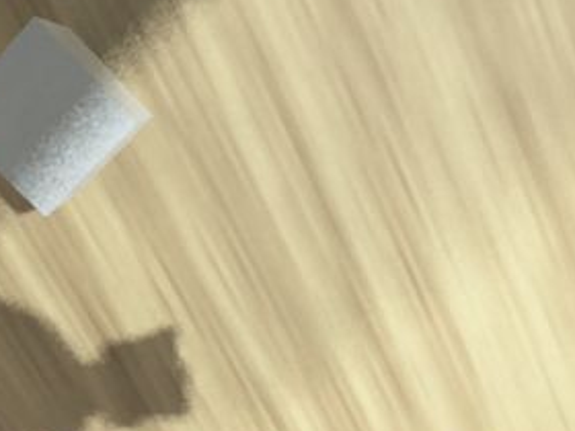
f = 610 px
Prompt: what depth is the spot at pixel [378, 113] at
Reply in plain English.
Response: Around 19.4 cm.

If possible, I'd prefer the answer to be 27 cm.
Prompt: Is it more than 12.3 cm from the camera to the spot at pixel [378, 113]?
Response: Yes.

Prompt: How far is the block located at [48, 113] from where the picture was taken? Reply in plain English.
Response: Roughly 15.1 cm.

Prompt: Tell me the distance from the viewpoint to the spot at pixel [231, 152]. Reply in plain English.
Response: I'd estimate 19.2 cm.

